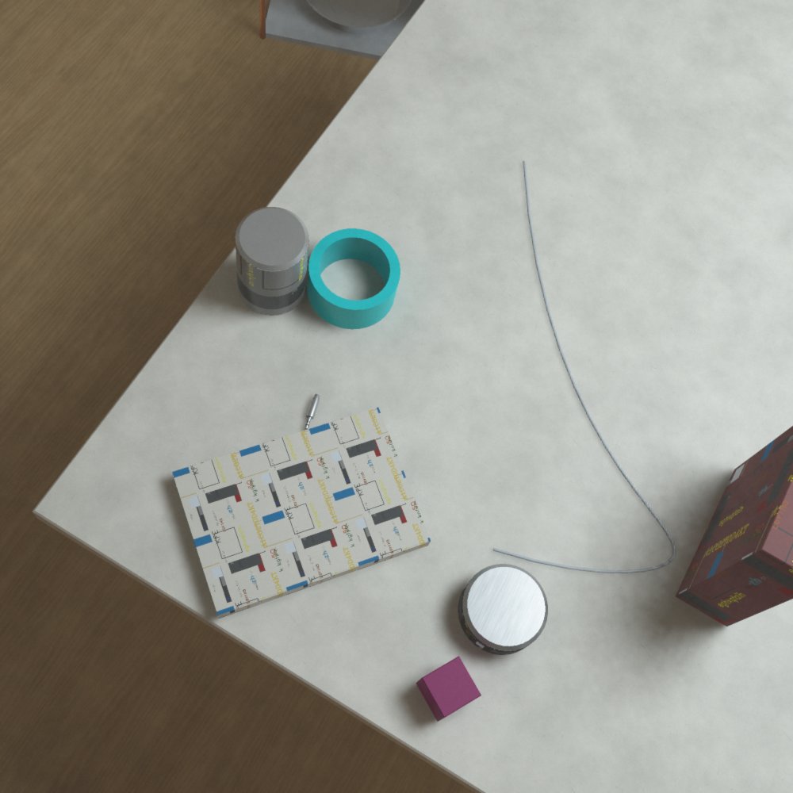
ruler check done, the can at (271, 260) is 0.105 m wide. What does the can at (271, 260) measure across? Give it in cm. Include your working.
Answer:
True size: about 10.5 cm (given)
No estimate is needed, so the answer is 10.5 cm.
